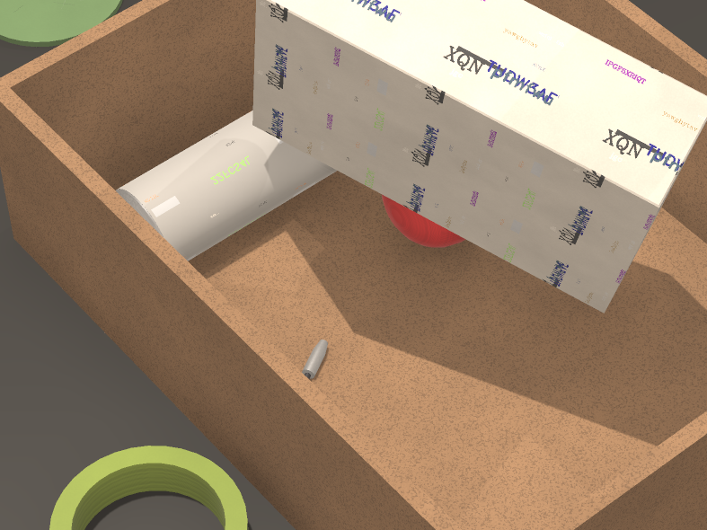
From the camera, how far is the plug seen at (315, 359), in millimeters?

1247

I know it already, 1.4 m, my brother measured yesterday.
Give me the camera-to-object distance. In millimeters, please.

1400

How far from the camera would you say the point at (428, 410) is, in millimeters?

1383

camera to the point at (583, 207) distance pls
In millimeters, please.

1269

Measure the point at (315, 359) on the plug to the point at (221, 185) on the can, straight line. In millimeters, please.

123

